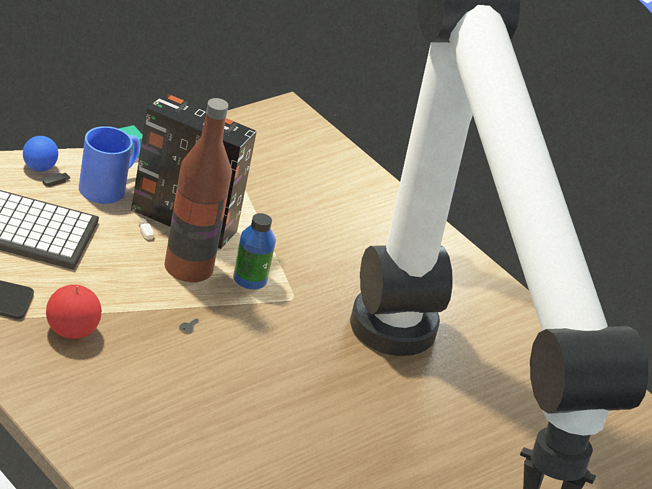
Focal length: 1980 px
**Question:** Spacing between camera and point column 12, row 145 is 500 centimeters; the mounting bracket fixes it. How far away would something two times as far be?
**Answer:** 1000 centimeters

